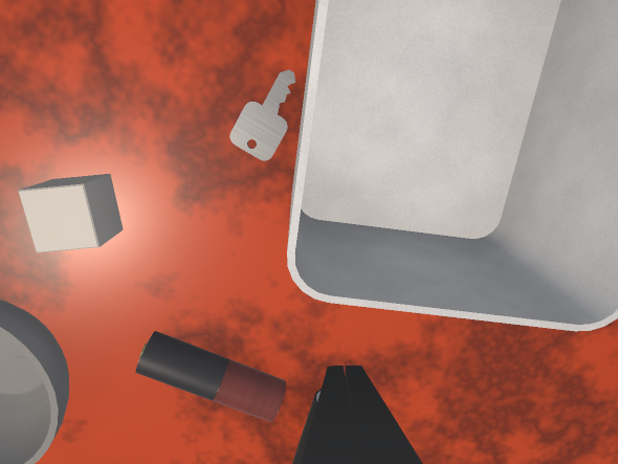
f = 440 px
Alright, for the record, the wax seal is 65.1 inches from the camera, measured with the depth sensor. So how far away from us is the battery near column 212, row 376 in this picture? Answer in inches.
approximately 8 inches

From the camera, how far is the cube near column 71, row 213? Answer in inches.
approximately 6.8 inches

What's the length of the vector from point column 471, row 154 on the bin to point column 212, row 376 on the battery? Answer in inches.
approximately 6.1 inches

